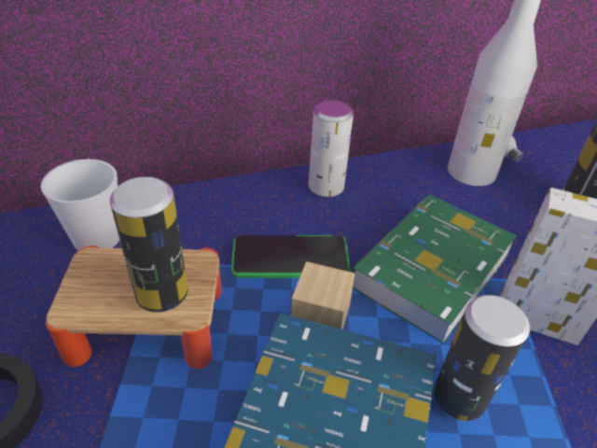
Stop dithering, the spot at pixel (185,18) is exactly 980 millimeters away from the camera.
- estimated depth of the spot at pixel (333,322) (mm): 703
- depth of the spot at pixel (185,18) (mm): 980
